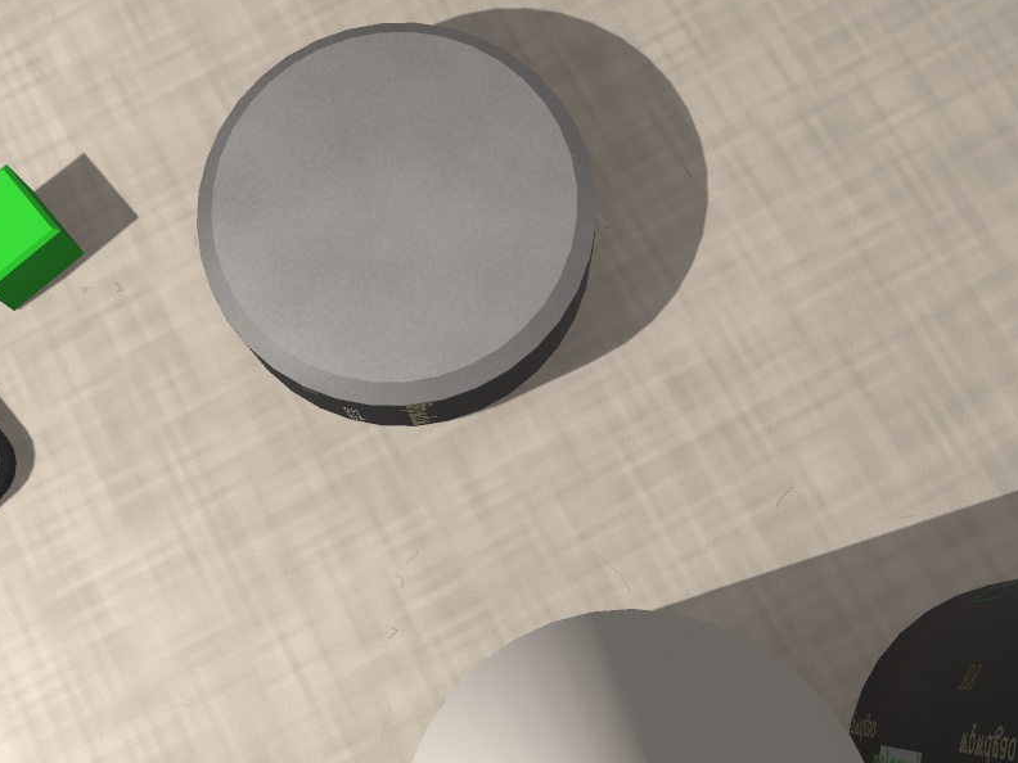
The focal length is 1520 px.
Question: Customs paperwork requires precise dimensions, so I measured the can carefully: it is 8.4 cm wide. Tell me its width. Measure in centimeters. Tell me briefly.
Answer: 8.4 cm wide.

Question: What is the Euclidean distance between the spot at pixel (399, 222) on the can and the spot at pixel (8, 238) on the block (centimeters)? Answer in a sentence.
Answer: I get 9 cm.

